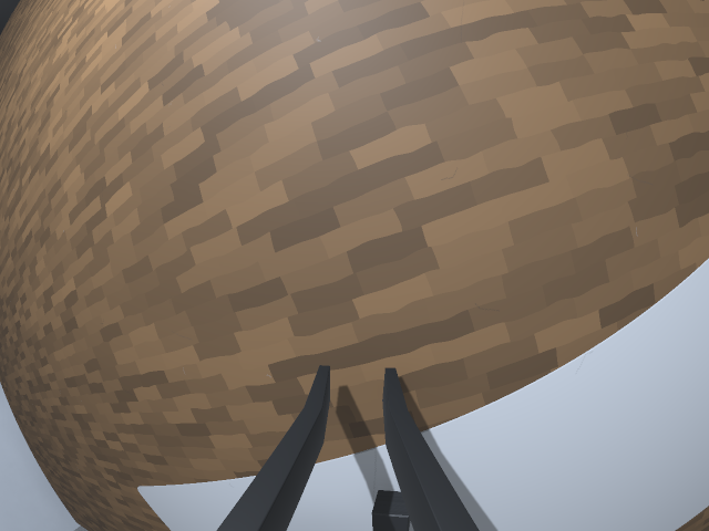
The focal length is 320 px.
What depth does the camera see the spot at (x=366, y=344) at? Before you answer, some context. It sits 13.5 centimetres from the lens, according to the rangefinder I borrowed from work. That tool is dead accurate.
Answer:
13.5 centimetres
